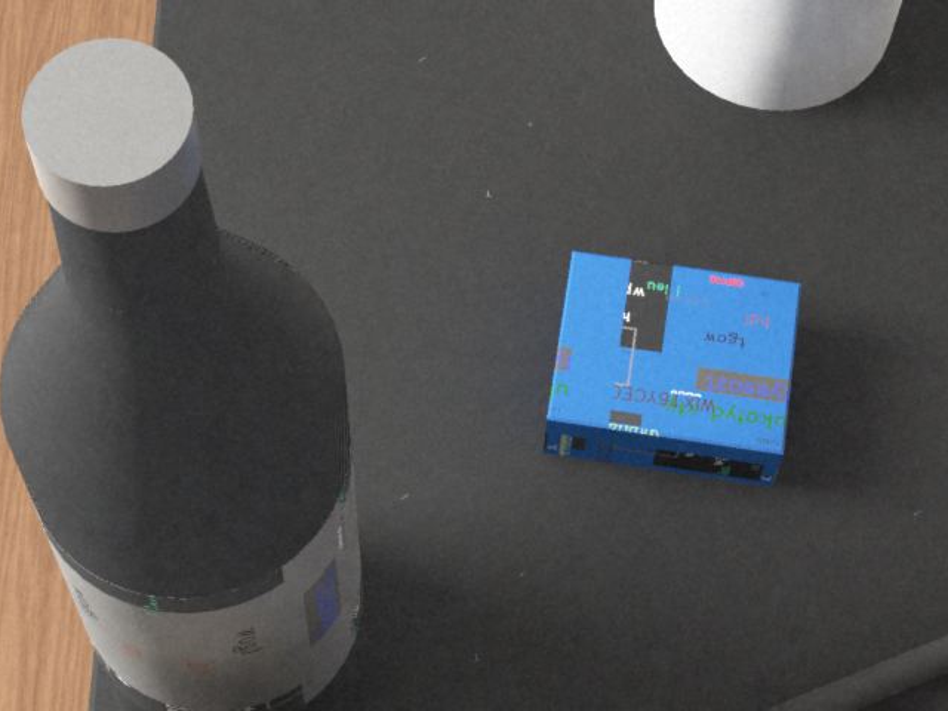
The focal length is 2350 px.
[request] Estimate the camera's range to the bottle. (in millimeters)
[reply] 476 mm
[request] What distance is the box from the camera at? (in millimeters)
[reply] 692 mm
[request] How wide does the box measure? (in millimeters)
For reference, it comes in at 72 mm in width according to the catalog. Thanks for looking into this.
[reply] 72 mm
